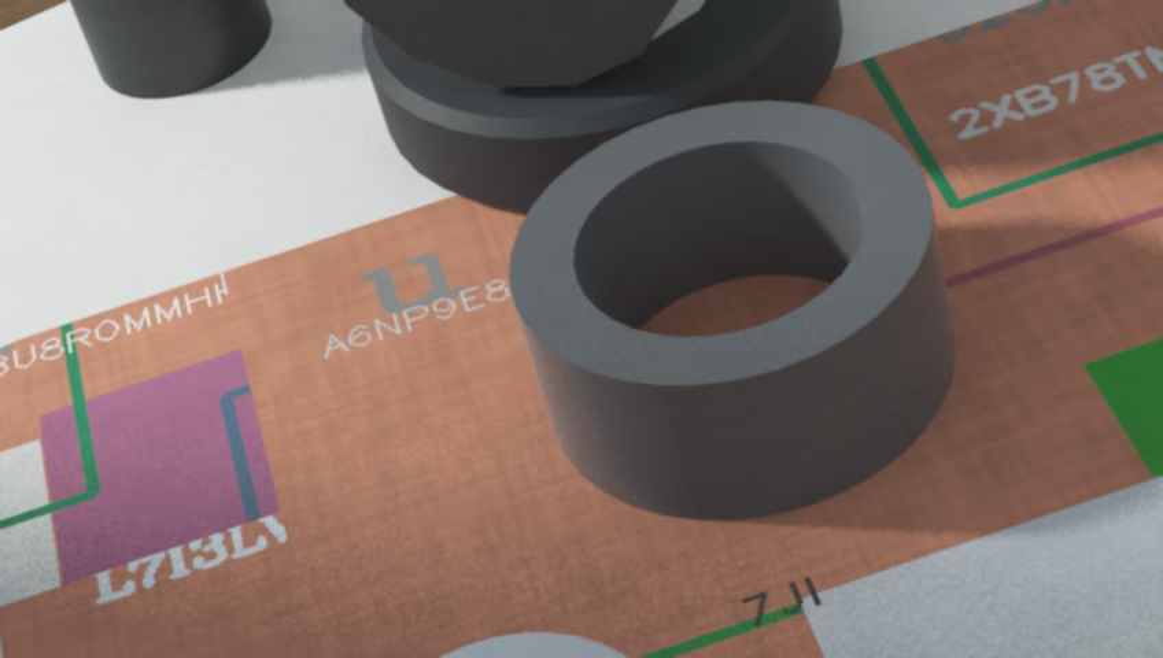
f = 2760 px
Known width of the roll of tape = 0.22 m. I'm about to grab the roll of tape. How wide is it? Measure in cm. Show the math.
Physical span ≈ 22.0 cm (as stated)
So the width is 22.0 cm.
